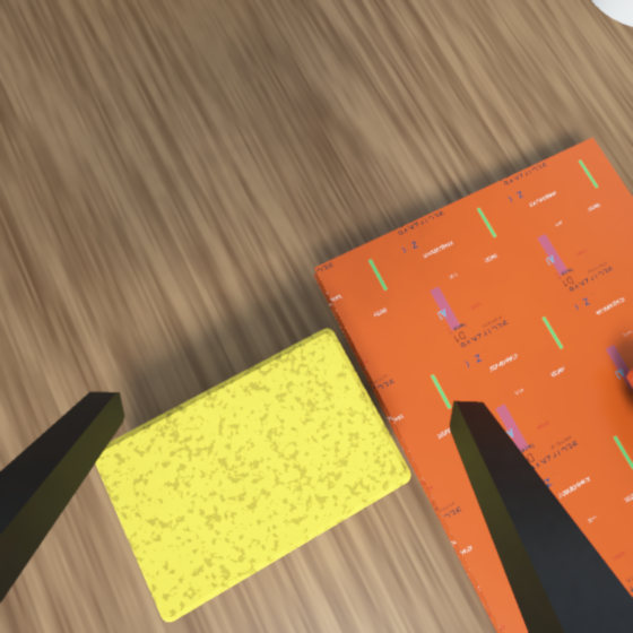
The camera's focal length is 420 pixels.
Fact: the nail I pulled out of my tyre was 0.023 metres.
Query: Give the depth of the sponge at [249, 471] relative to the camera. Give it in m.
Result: Around 0.142 metres
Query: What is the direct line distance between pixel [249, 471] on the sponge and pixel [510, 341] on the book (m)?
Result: Around 0.116 metres
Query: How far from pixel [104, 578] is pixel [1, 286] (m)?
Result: Around 0.128 metres
